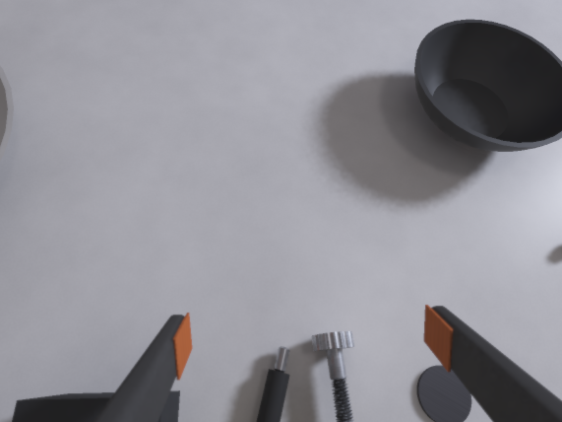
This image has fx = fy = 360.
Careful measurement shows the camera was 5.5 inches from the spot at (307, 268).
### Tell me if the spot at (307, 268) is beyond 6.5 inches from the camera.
no

